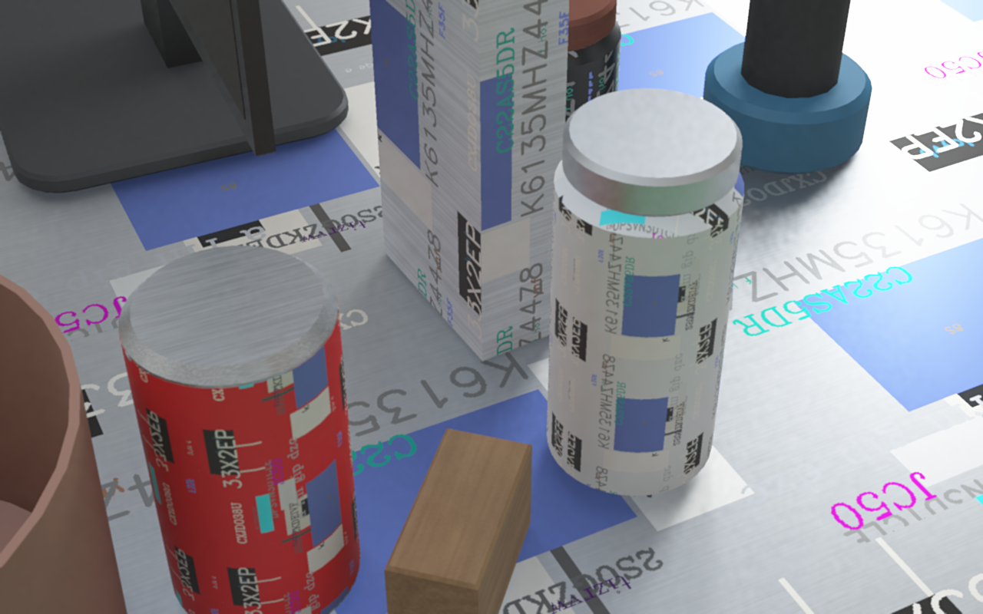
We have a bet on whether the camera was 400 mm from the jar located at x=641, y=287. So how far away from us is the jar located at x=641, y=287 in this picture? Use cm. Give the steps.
Real span: about 6.1 cm
Opposite edges: (551, 288), (730, 295)
Span in the image = sqrt((730 - 551)^2 + (295 - 288)^2) = 179 px
Focal length: about 1470 px
Depth = focal length * real span / span in the image = 1470 * 6.1 / 179 = 50.1 cm
